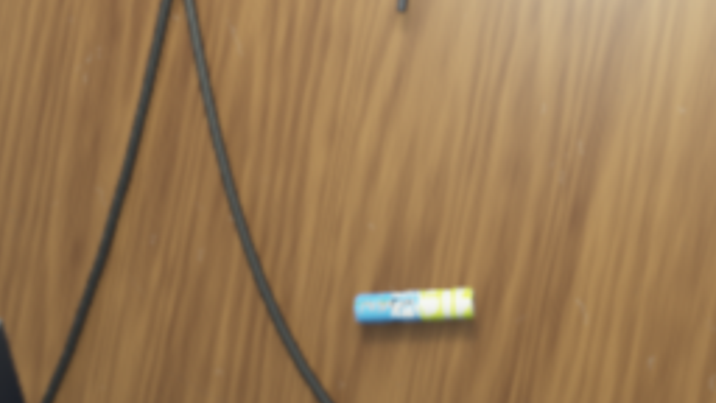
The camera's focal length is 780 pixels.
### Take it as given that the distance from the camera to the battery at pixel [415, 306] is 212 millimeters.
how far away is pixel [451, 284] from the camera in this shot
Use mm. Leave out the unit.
216

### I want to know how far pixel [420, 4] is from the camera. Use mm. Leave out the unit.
214

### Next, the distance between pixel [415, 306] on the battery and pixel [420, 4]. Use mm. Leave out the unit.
83

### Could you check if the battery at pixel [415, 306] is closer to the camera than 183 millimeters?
No

